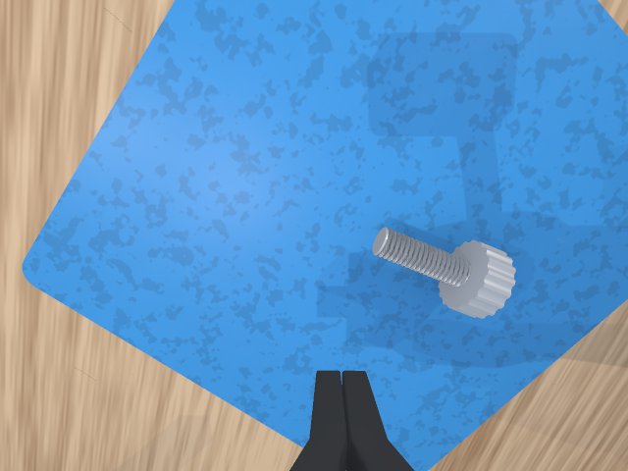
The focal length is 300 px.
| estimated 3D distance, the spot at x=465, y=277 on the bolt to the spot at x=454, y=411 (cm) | 12 |
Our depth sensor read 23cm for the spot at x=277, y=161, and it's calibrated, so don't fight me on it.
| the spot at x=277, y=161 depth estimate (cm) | 23 |
